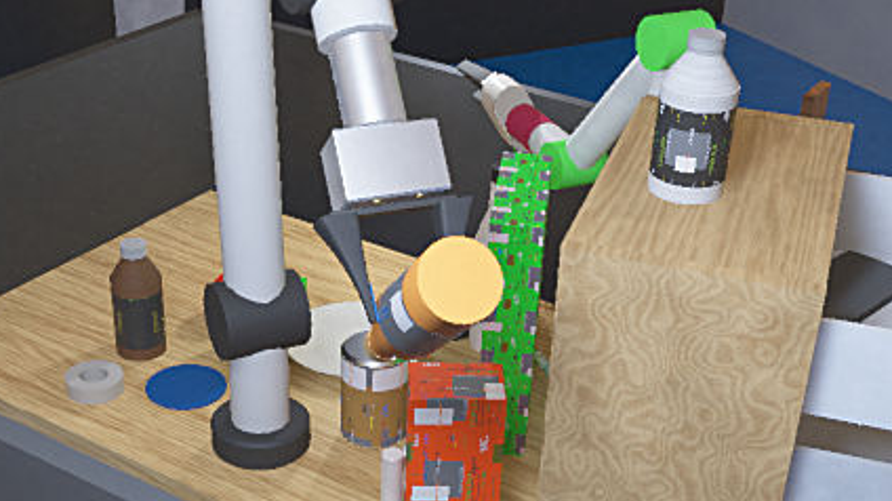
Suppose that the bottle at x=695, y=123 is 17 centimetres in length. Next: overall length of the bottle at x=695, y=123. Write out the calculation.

Real size = 17.0 cm (given)
Answer: 17.0 cm
